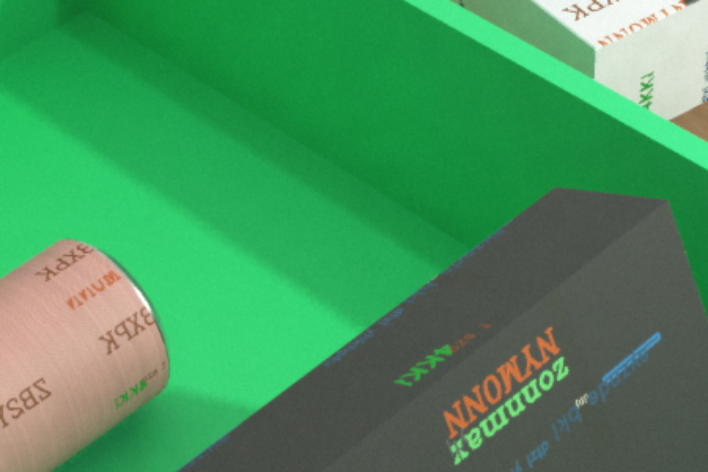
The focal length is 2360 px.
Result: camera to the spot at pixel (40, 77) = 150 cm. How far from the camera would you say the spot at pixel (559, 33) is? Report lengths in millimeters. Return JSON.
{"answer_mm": 1400}

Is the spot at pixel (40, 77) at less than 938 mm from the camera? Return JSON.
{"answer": false}

